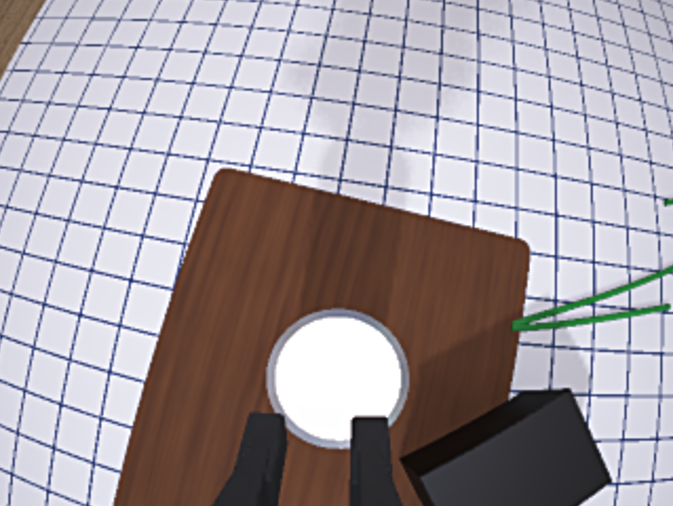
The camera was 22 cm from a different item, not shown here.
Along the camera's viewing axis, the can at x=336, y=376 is 17.2 cm out.
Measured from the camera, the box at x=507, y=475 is 22.2 cm away.
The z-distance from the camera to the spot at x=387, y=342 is 17.6 cm.
